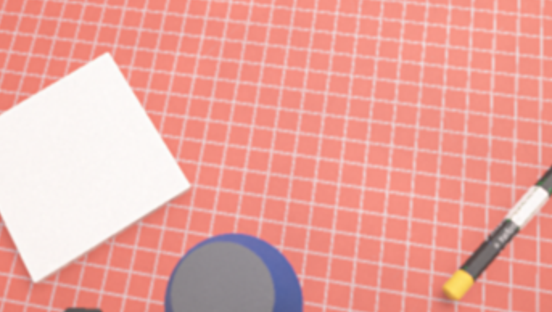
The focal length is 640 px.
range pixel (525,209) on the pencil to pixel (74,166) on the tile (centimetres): 24.4
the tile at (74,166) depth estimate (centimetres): 35.4
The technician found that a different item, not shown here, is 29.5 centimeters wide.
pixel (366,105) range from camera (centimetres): 37.2
